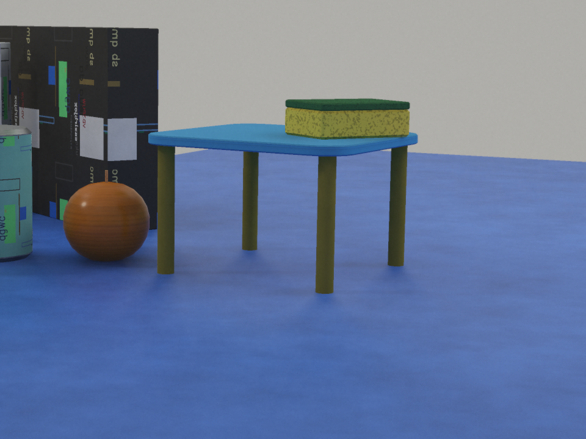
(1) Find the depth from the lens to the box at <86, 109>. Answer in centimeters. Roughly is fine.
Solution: Around 125 cm.
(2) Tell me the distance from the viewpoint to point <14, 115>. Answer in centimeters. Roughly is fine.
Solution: Around 138 cm.
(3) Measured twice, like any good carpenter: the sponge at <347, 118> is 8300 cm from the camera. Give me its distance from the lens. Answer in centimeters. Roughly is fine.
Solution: I think there's been a mix-up: it looks like 100 cm, not 8300 cm.
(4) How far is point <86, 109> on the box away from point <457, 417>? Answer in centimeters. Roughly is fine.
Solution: Around 69 cm.
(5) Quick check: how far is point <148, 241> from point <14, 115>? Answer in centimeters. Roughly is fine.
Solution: Around 28 cm.
